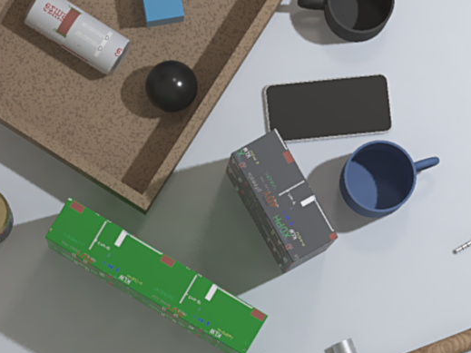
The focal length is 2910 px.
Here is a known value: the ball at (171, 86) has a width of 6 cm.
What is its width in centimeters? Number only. 6
